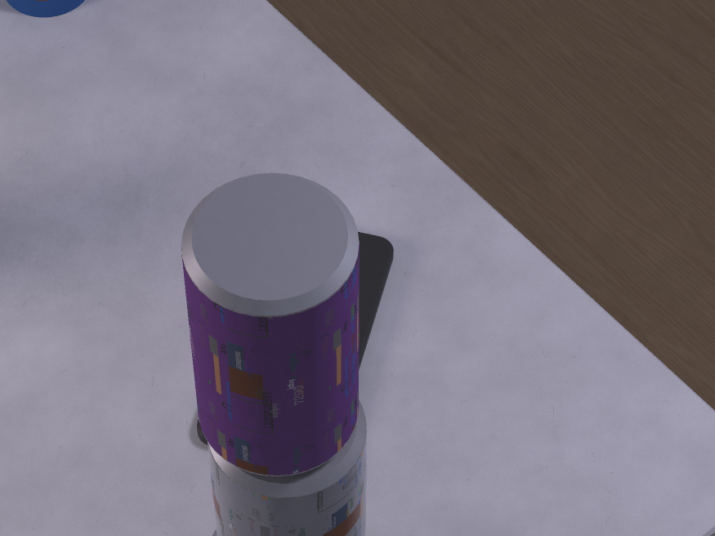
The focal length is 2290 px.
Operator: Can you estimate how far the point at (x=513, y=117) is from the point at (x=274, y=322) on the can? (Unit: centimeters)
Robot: 169 cm
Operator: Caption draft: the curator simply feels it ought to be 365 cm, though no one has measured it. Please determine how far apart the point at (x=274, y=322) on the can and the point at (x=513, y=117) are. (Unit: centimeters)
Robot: 169 cm
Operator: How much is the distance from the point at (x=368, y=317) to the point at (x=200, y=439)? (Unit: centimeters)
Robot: 12 cm
